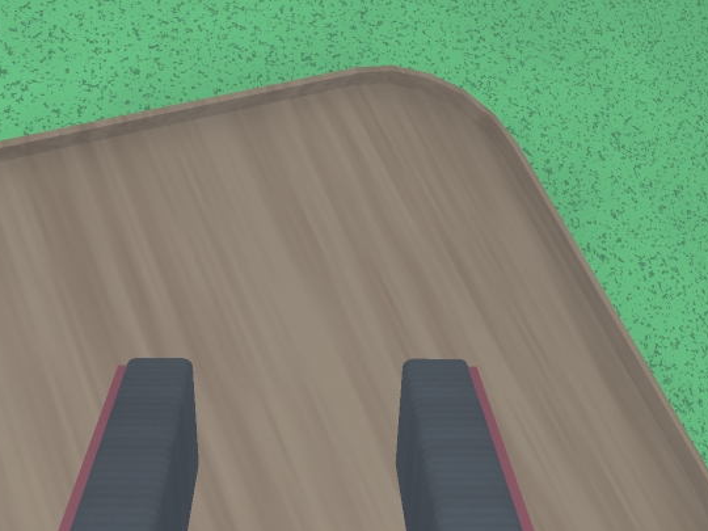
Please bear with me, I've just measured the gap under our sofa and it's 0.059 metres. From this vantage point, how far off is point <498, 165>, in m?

0.31

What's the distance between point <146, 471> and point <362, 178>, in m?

0.202

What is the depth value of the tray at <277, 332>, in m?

0.253

